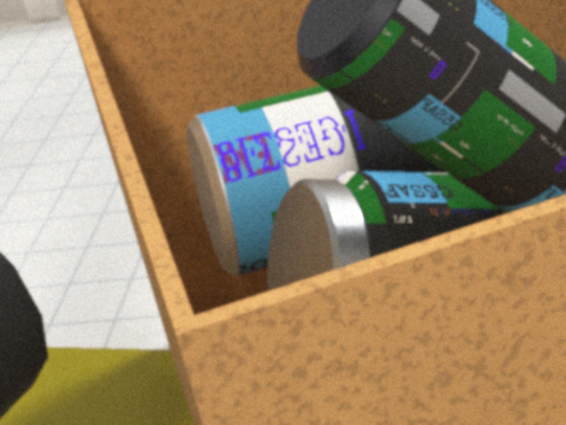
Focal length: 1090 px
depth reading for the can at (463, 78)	32 centimetres.
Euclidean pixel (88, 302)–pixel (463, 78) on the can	42.3 centimetres.
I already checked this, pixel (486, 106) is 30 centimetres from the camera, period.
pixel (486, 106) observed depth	30 centimetres.
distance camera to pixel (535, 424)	29.7 centimetres.
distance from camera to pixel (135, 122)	51.8 centimetres.
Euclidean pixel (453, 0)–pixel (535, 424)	11.8 centimetres.
